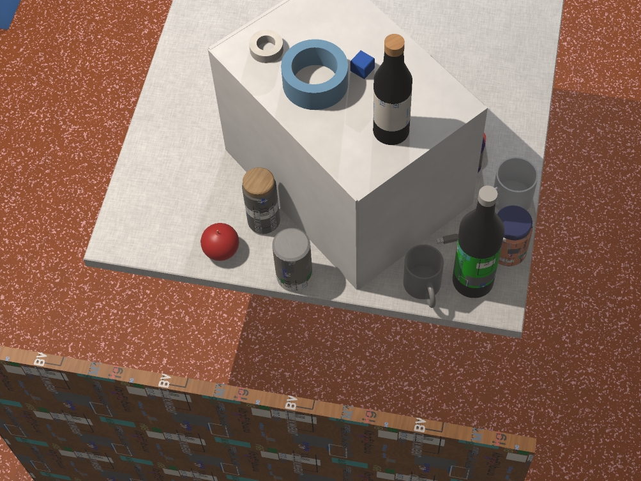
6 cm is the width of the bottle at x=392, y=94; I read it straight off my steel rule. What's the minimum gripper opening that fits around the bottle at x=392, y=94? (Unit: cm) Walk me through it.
Physical size ≈ 6.0 cm, as given
So the width is 6.0 cm.
